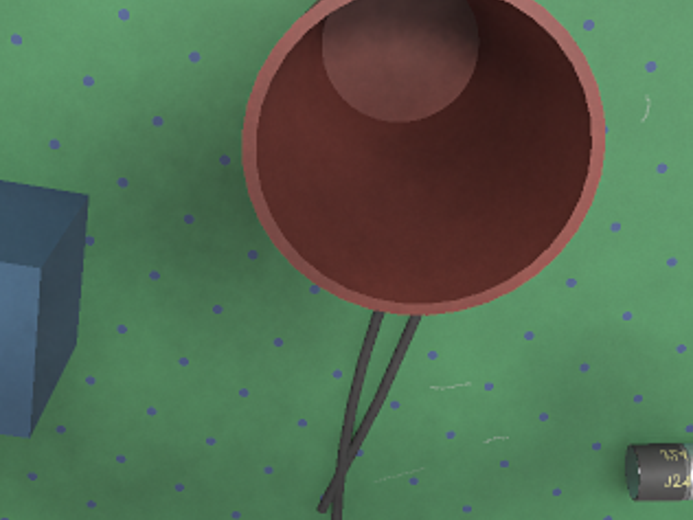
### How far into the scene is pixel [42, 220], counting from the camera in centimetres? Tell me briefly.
Roughly 31.6 cm from the viewpoint.

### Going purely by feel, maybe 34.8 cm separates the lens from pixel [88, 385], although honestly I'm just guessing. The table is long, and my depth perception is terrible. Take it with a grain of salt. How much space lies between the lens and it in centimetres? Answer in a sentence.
It's roughly 37.2 cm from the lens.

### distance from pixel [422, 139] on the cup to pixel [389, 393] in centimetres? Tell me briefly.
About 10.7 cm.

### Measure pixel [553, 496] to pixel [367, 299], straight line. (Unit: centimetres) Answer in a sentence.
My estimate is 19.5 cm.

